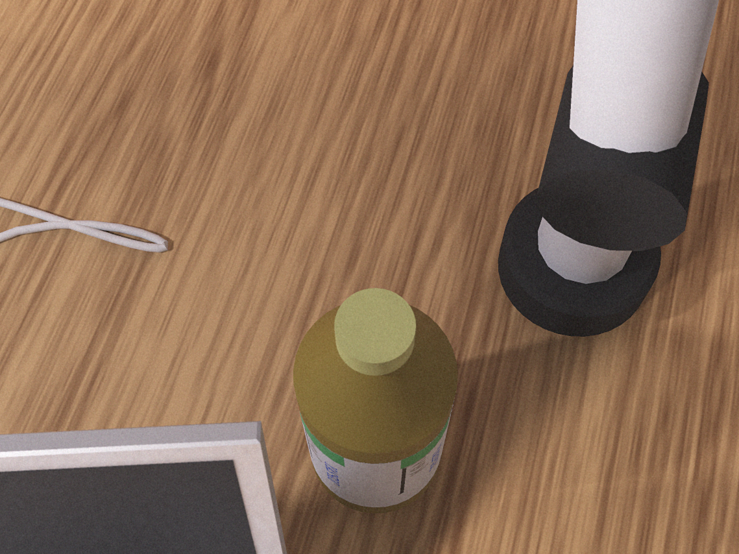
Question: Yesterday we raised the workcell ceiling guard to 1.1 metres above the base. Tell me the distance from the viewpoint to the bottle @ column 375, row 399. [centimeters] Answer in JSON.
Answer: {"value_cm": 35.7}

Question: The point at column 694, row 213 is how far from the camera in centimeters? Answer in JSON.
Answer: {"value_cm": 55.1}

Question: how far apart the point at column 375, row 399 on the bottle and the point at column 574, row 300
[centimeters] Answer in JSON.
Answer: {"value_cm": 17.2}

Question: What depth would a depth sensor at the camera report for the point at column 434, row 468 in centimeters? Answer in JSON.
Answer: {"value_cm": 45.4}

